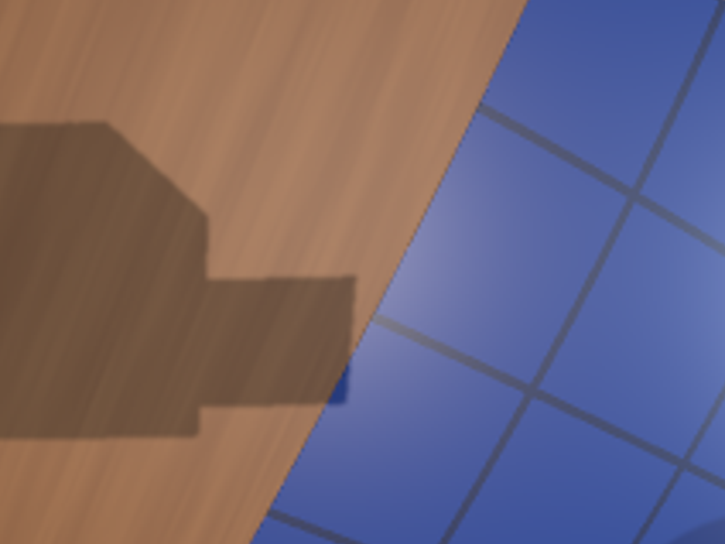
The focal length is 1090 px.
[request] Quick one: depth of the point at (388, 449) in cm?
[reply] 25.3
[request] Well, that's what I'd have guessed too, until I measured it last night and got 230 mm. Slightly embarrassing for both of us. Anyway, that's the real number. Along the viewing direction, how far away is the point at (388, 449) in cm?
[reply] 23
